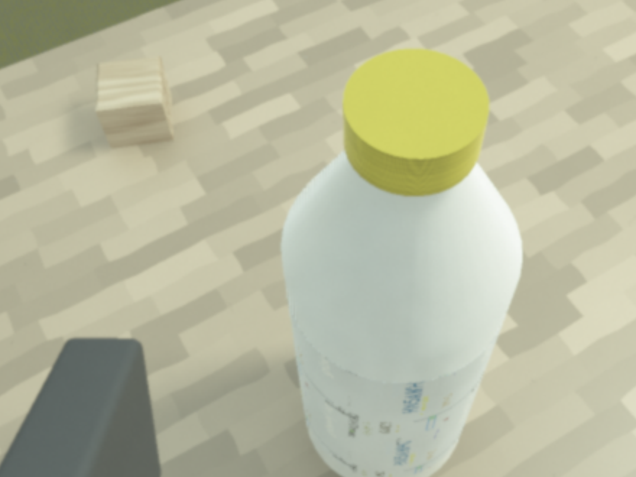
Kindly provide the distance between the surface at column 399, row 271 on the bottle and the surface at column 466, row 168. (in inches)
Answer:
1.2
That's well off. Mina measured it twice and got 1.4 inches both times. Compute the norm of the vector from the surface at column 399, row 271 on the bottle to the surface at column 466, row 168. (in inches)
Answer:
1.4
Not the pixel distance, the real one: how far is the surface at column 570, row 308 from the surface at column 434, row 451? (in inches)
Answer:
4.8
